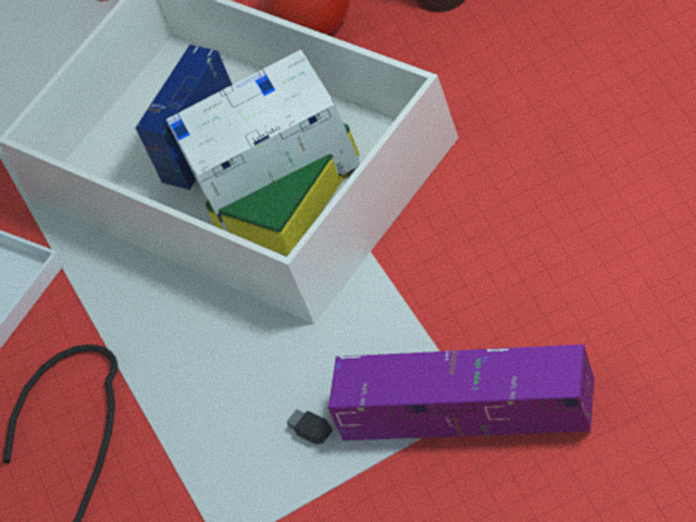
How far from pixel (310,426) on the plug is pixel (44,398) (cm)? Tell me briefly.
Pixel (310,426) on the plug and pixel (44,398) are 23 cm apart.
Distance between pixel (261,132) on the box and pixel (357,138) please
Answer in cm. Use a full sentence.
The distance from pixel (261,132) on the box to pixel (357,138) is 11 cm.
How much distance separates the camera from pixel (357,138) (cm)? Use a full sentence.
Relative to the camera, pixel (357,138) sits at a depth of 199 cm.
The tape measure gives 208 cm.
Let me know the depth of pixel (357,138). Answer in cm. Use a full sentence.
Relative to the camera, pixel (357,138) sits at a depth of 208 cm.
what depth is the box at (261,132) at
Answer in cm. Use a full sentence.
The box at (261,132) has a depth from the camera of 199 cm.
